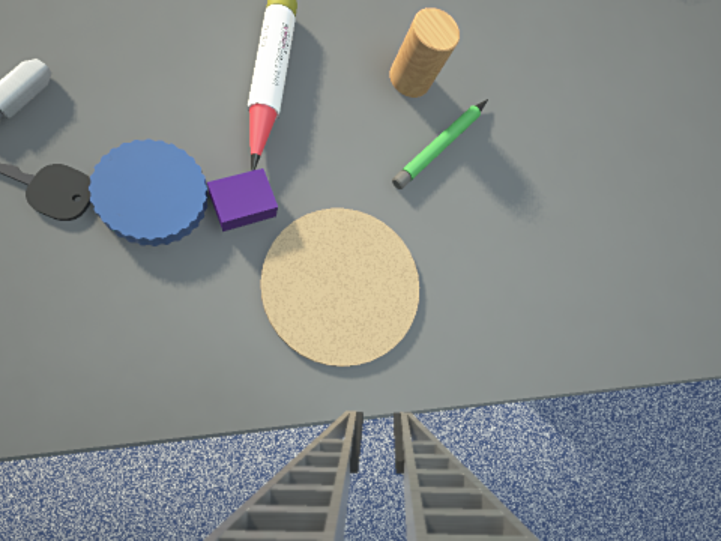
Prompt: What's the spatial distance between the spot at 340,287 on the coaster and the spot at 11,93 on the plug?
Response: Approx. 7.4 inches.

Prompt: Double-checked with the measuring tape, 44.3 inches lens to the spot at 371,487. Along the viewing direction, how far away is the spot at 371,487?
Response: 44.3 inches.

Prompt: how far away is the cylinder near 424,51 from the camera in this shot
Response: Approx. 10.8 inches.

